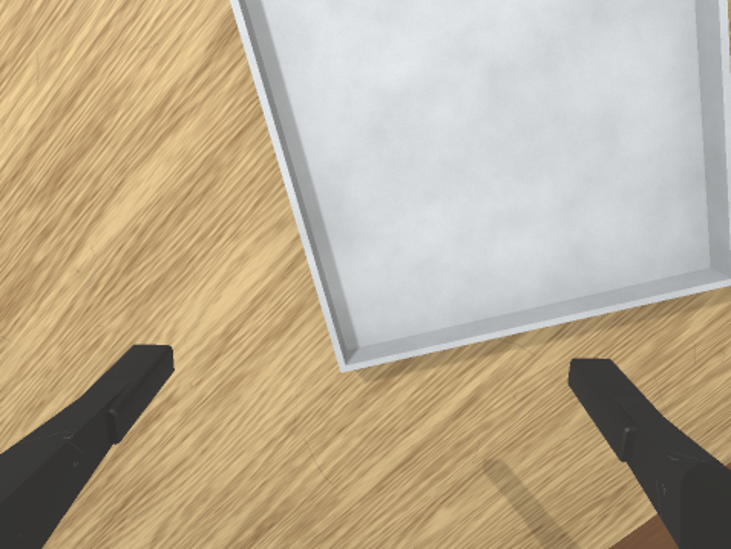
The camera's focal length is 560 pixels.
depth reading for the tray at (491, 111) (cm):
32.6
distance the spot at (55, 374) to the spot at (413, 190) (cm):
27.3
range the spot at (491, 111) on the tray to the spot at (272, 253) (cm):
15.8
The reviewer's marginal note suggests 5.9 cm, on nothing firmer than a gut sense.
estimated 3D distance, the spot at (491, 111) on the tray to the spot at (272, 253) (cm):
15.8
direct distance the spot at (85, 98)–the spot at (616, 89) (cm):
30.7
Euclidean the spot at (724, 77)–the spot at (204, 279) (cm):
31.9
